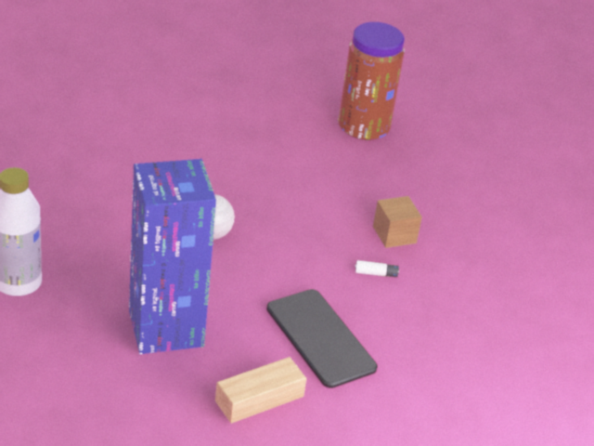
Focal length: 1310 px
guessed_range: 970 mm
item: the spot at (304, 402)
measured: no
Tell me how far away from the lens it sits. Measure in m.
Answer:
1.38
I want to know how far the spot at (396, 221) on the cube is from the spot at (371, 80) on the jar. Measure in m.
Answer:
0.22
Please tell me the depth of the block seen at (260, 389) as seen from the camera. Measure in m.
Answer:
1.35
